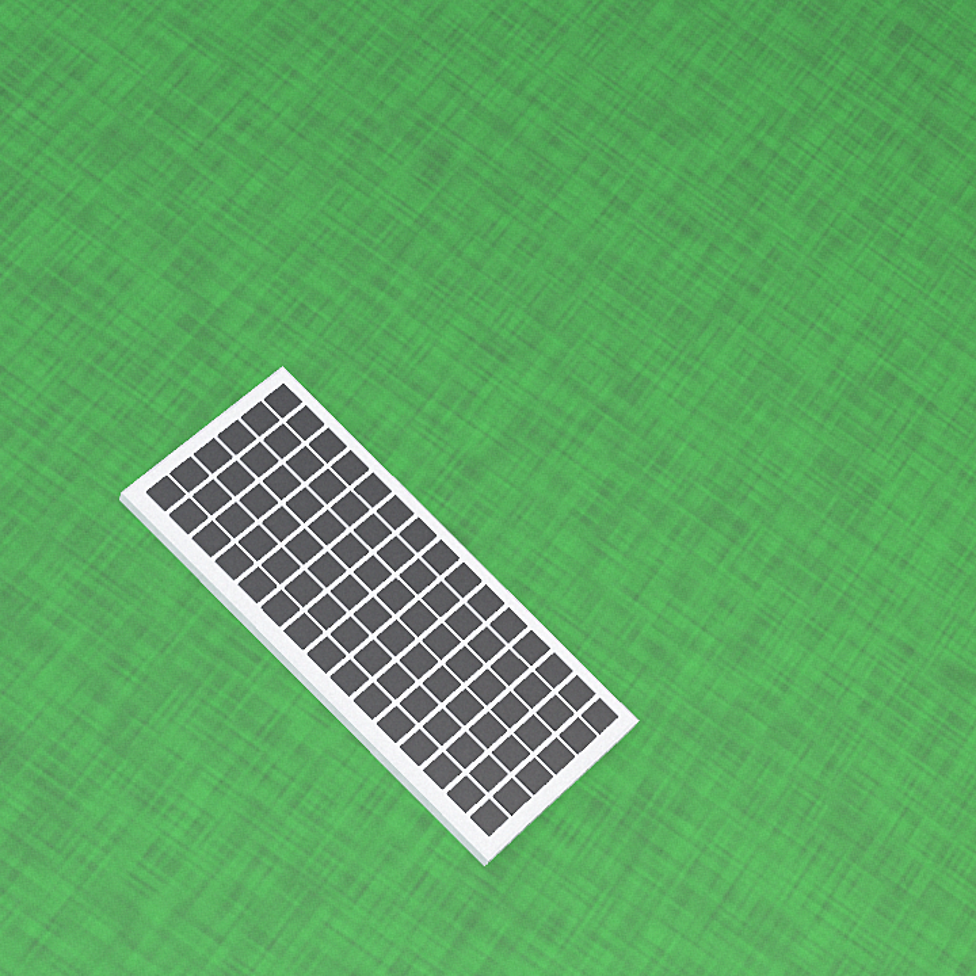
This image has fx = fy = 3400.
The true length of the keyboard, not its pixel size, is 30 cm.
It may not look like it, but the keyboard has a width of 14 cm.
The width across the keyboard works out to 14 cm.
